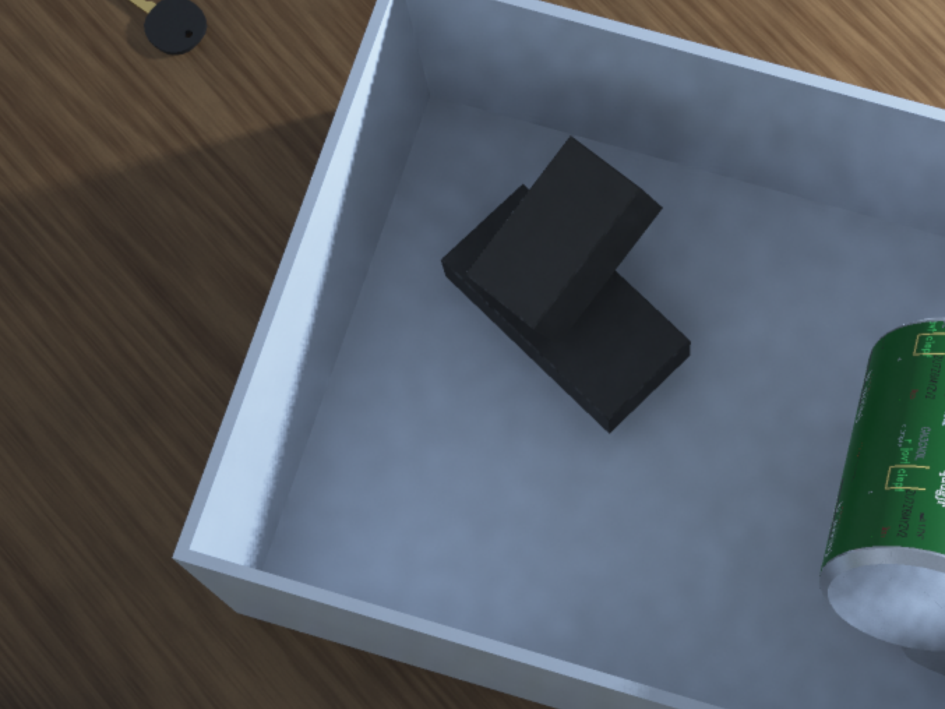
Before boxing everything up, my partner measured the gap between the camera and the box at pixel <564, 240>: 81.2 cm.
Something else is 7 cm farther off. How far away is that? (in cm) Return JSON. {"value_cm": 88.2}
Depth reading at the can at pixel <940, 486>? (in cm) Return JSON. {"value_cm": 70}
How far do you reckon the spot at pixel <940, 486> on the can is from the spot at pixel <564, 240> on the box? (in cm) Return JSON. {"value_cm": 20.2}
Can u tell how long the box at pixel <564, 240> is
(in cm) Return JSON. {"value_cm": 7.2}
